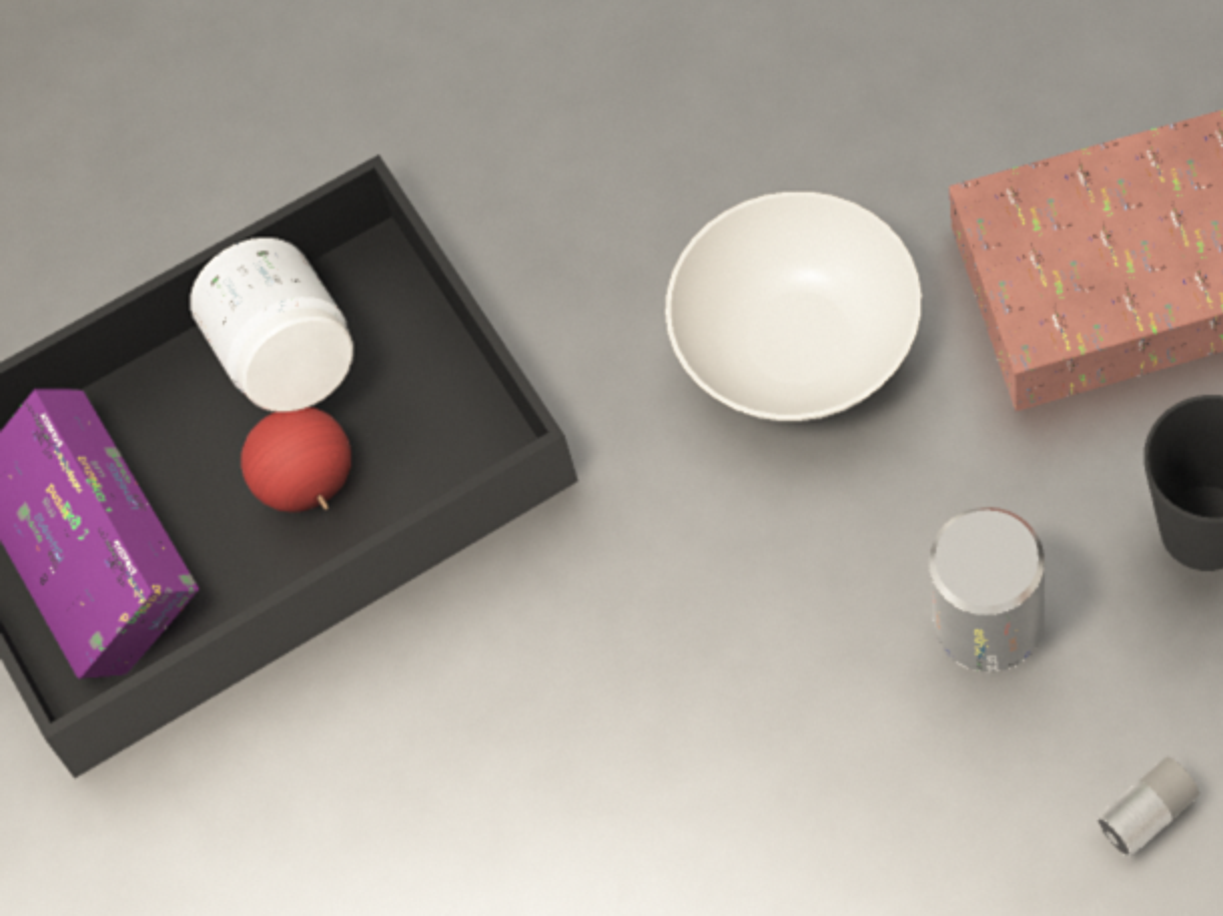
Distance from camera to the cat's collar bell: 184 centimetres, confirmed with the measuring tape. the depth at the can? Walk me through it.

Actual size ≈ 7.2 cm
Opposite edges: (931, 589), (1043, 589)
Apparent size = 1043 − 931 = 112 px
Focal length ≈ 3350 px
Distance from the camera = focal length × actual size ÷ apparent size = 3350 × 7.2 ÷ 112 = 215.4 cm
